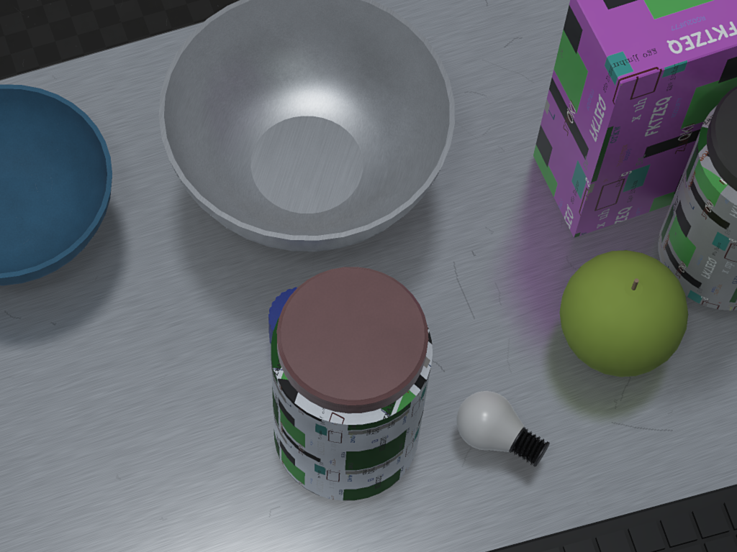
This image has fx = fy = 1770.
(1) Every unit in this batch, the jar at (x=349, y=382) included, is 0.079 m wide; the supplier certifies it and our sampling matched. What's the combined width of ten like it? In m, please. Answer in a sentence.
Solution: Going by the figure you gave, it's 0.79 m.
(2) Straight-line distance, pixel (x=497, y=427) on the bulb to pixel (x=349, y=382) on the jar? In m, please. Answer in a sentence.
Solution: Taking depth into account, pixel (x=497, y=427) on the bulb and pixel (x=349, y=382) on the jar are 0.144 m apart.
